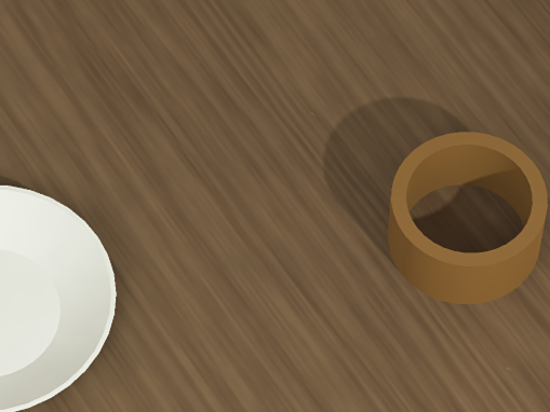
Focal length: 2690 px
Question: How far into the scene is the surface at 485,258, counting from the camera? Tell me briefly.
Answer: Maybe 1.6 meters.

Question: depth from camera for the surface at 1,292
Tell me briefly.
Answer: It's 1.64 meters away.

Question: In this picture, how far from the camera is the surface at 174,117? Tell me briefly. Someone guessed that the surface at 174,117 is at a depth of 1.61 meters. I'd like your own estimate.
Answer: The camera is 1.71 meters from the surface at 174,117.

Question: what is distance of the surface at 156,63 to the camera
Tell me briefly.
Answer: It's about 1.73 meters away.

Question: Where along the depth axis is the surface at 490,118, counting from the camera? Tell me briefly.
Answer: Roughly 1.71 meters from the viewpoint.

